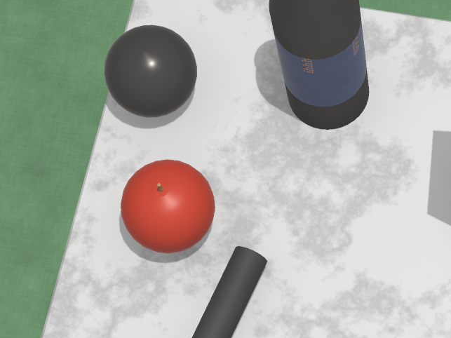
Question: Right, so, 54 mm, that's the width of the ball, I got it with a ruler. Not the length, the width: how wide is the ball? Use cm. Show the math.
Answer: Physical span = 5.4 cm (as stated)
No estimate is needed, so the answer is 5.4 cm.
